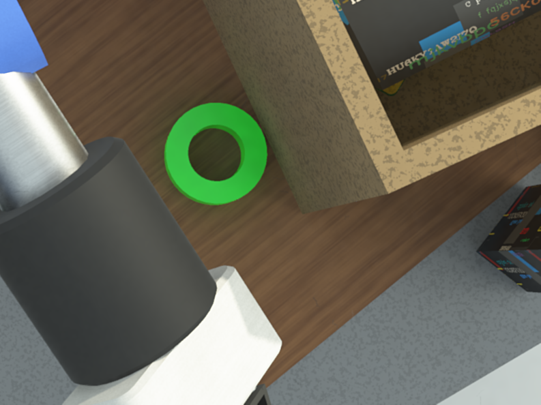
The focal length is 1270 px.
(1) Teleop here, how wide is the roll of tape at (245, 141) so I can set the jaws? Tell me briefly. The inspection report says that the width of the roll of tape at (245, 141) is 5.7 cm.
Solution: The width of the roll of tape at (245, 141) is 5.7 cm.
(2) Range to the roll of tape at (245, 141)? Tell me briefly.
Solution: The camera sees the roll of tape at (245, 141) at a depth of 71.4 cm.
